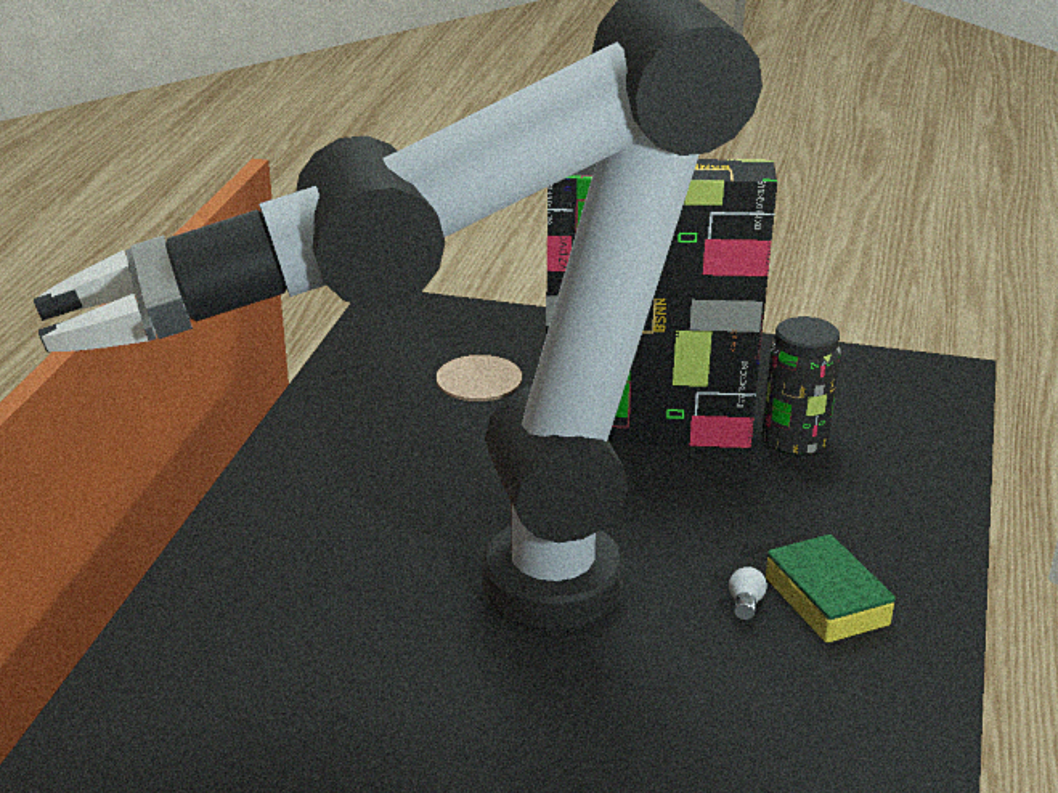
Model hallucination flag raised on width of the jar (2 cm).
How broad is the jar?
6 cm

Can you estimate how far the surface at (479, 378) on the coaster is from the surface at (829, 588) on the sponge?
49 cm

